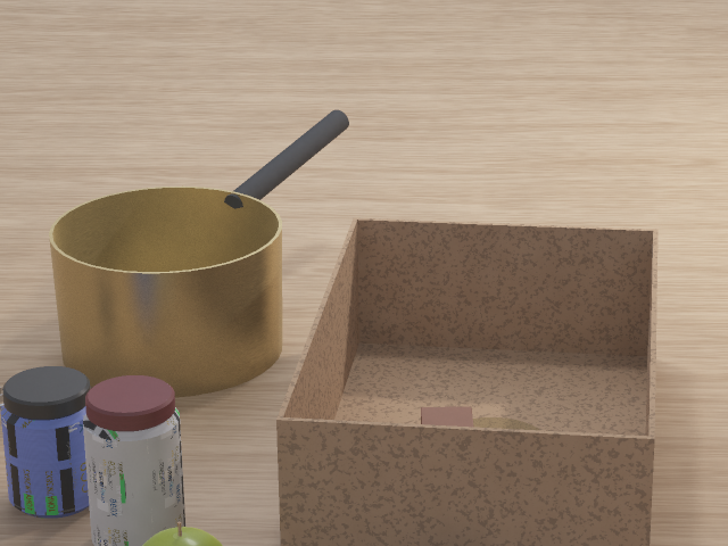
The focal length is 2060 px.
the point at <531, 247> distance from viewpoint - 1.76 m
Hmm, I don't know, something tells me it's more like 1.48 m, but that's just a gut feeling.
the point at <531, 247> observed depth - 1.76 m
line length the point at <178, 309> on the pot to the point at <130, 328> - 0.04 m
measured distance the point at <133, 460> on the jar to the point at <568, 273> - 0.48 m
